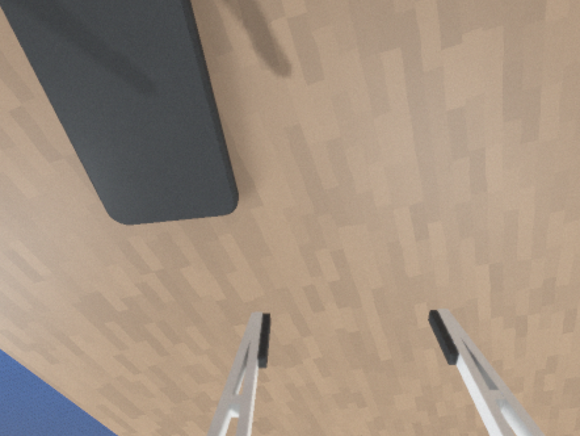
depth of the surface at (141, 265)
23.1 centimeters.
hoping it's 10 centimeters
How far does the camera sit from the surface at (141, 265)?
23.1 centimeters.
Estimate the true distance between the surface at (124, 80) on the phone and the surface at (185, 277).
12.6 centimeters.
